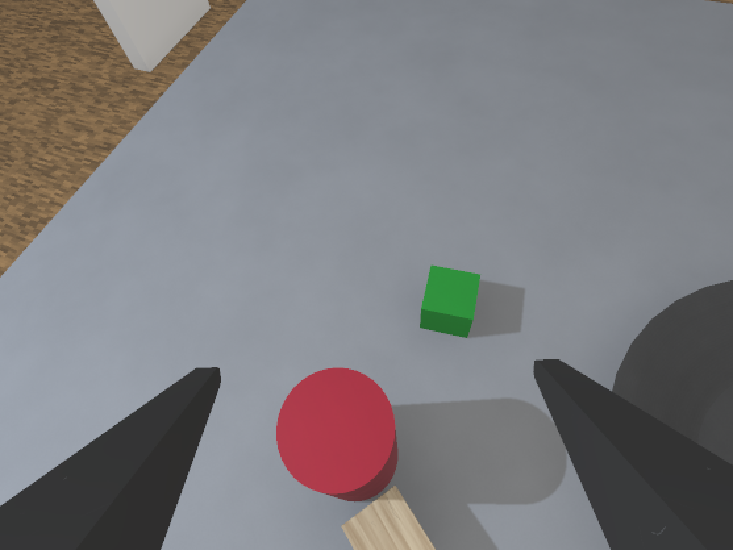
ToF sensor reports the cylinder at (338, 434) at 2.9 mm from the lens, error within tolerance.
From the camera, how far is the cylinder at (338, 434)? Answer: About 170 mm, going by the photo. Is 2.9 mm a typo?
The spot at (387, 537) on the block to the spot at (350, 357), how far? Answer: 96 mm
